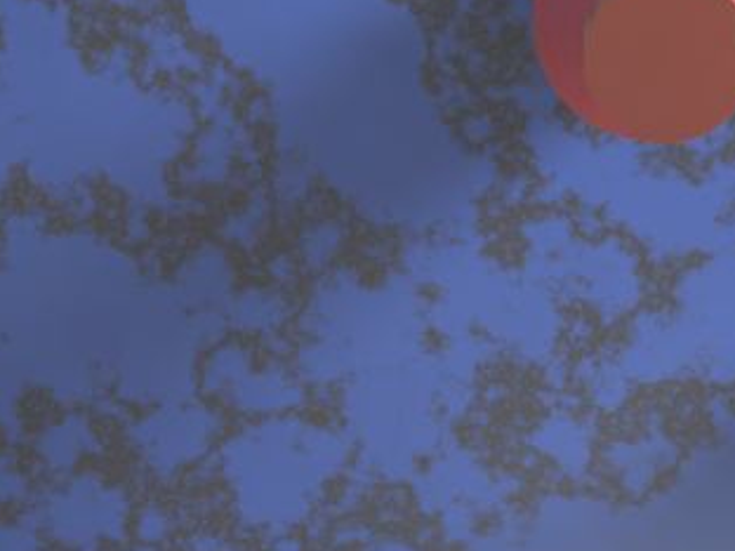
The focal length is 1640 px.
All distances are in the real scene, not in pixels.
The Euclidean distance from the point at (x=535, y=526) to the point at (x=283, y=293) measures 100 mm.
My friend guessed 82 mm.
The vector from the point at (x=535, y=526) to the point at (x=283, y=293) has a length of 100 mm.
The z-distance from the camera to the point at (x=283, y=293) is 464 mm.
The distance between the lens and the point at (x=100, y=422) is 481 mm.
